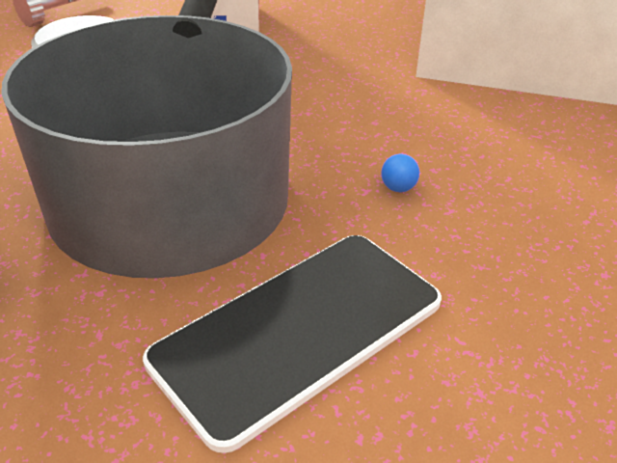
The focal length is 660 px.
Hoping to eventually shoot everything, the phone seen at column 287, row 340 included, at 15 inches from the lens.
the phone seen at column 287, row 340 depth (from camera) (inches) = 14
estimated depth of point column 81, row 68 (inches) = 18
